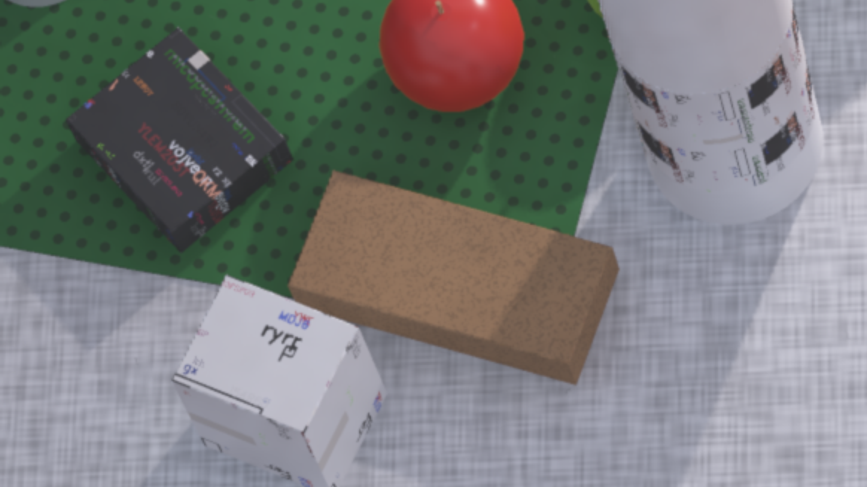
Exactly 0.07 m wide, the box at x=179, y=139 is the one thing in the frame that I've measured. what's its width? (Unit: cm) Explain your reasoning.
Real span = 7.0 cm, as given
Answer: 7.0 cm
